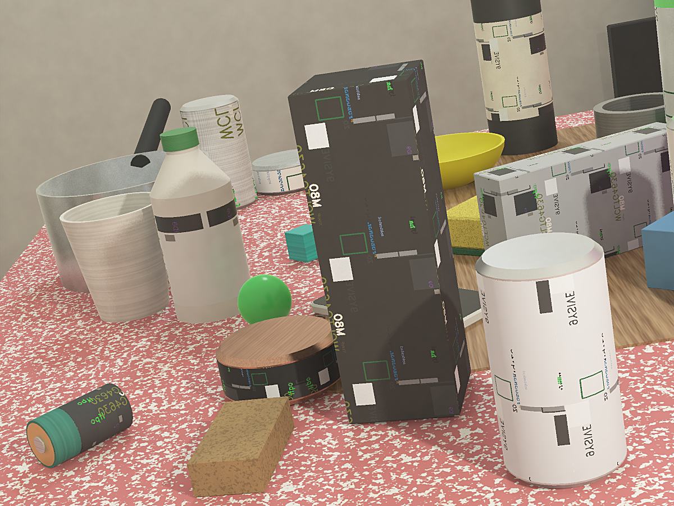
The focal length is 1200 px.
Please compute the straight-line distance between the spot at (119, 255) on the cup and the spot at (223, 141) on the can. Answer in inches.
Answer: 13.5in
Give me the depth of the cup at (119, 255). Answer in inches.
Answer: 39.5in
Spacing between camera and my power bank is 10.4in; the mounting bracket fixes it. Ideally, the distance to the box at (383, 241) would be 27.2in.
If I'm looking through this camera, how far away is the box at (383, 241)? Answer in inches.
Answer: 27.6in
